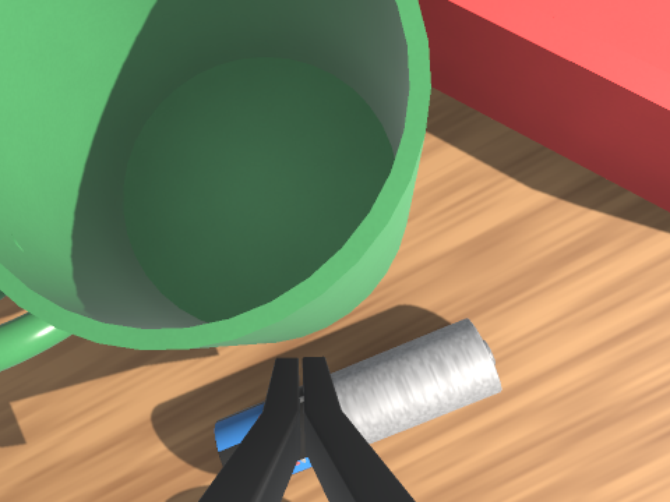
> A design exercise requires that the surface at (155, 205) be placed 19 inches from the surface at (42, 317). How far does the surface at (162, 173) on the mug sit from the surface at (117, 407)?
Roughly 2.5 inches.
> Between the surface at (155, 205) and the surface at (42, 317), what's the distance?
About 3.2 inches, straight-line.
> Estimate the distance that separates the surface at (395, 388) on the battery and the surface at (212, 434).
roughly 2 inches
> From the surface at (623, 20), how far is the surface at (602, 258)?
Just about 2.4 inches.
